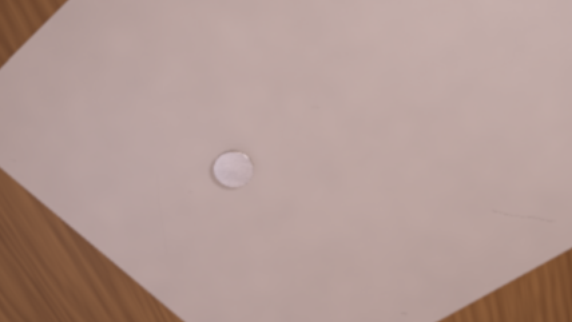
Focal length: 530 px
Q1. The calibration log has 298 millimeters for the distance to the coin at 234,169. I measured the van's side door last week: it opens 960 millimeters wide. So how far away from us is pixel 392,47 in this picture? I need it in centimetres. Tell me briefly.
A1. Measured from the camera, pixel 392,47 is 26.8 centimeters away.

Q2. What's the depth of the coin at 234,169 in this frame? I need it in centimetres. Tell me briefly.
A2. Along the camera's viewing axis, the coin at 234,169 is 29.8 centimeters out.

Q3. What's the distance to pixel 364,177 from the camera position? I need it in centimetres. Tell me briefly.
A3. Along the camera's viewing axis, pixel 364,177 is 30.2 centimeters out.

